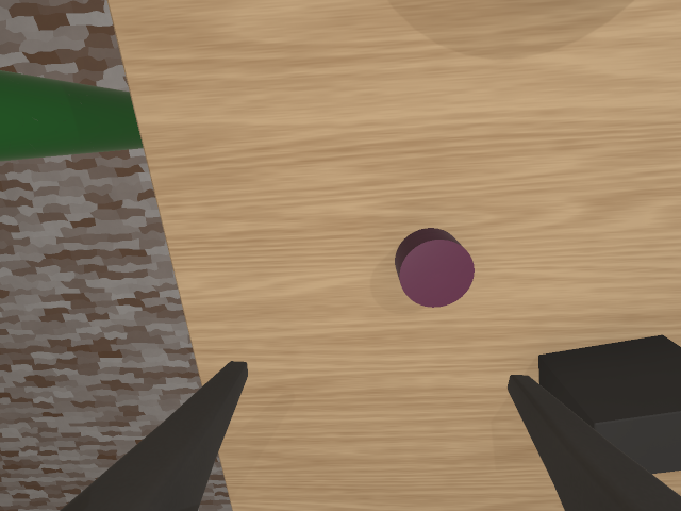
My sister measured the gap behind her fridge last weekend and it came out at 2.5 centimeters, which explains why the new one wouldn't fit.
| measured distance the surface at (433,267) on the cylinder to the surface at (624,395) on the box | 16.4 centimeters |
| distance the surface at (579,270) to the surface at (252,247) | 26.1 centimeters |
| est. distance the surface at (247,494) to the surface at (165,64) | 41.6 centimeters |
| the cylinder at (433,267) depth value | 24.3 centimeters |
